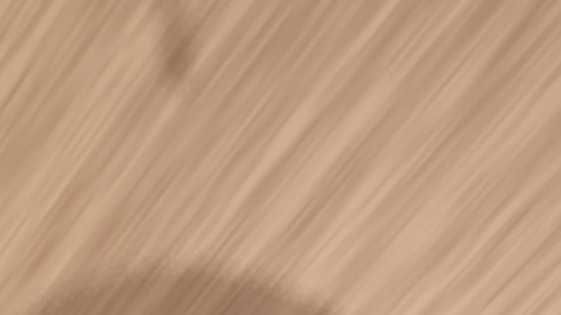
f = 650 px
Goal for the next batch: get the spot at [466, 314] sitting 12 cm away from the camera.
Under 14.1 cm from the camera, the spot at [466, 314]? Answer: No.
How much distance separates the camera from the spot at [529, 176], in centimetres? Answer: 15.7 cm.
